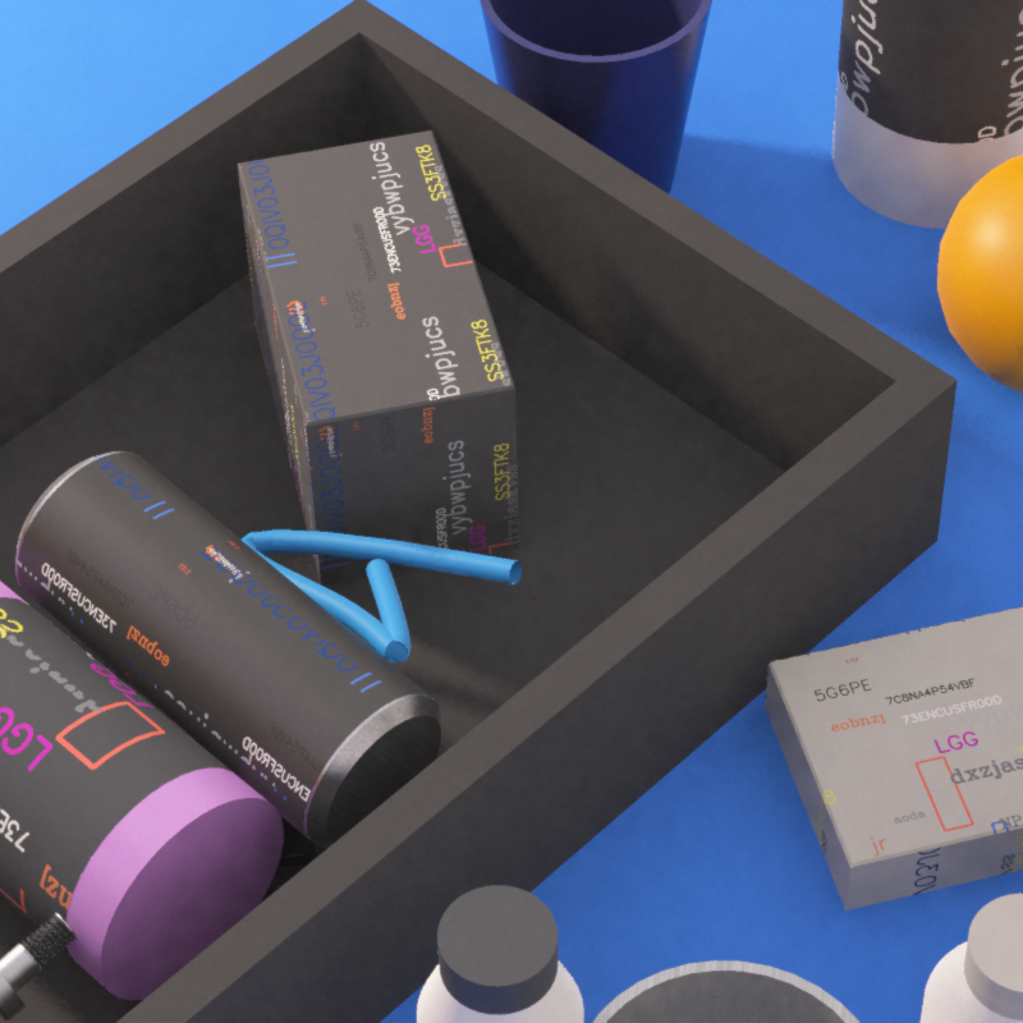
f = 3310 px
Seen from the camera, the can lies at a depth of 935 millimetres.
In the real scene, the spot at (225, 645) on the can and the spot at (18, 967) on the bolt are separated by 107 millimetres, point to point.
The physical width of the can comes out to 52 millimetres.
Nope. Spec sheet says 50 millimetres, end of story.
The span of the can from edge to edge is 50 millimetres.
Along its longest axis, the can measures 132 millimetres.
